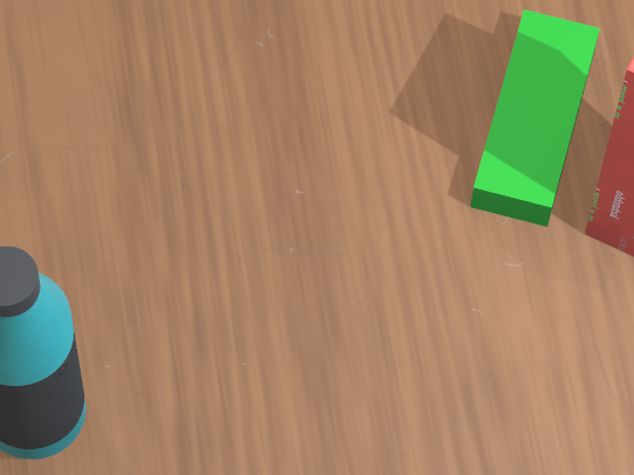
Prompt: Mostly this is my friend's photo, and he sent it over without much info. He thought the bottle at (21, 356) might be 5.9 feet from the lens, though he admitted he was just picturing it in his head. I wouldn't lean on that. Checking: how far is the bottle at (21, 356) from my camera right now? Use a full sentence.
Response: Seen from the camera, the bottle at (21, 356) lies at a depth of 4.1 feet.

